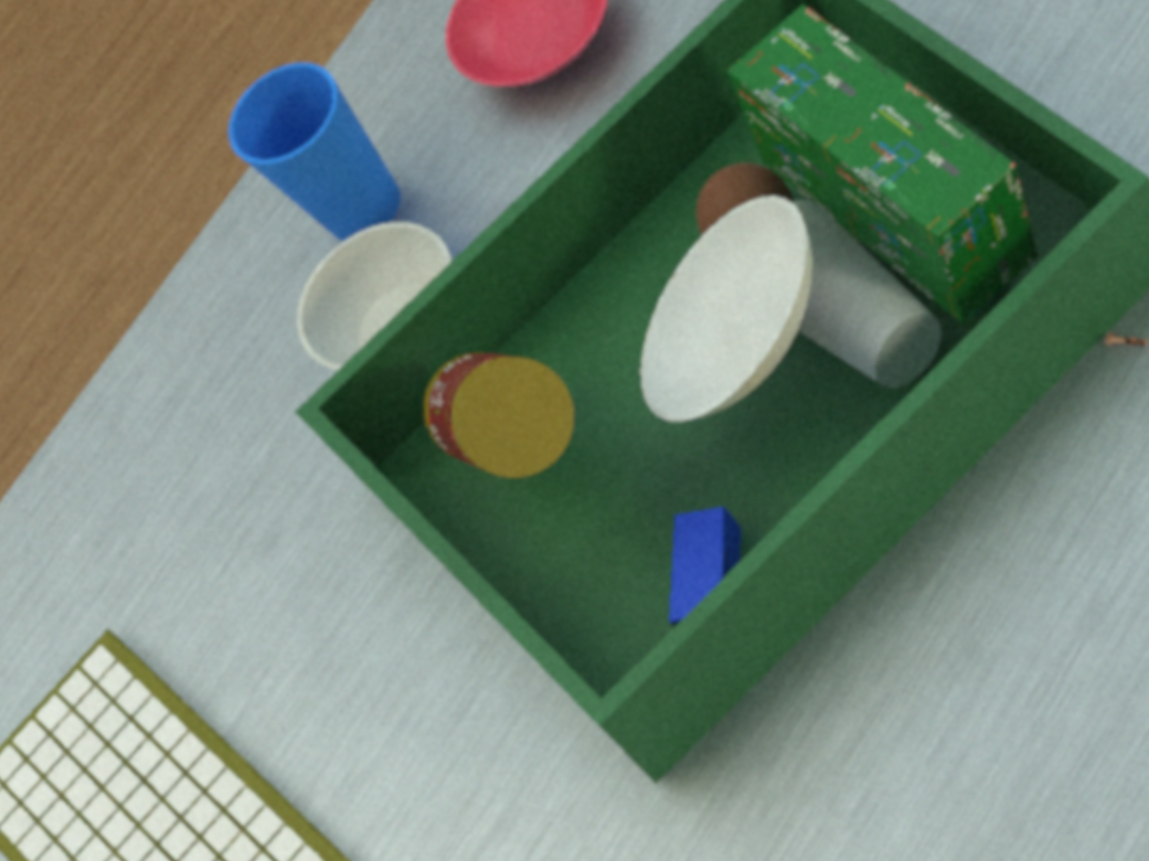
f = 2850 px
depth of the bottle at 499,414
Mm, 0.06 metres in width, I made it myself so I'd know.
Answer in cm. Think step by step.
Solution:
True span = 6.0 cm (as stated)
Edge pixels: (480, 467), (516, 359)
Span in pixels = sqrt((516 - 480)**2 + (467 - 359)**2) = 114 px
Distance = focal length * true span / span in pixels = 2850 * 6.0 / 114 = 150.0 cm
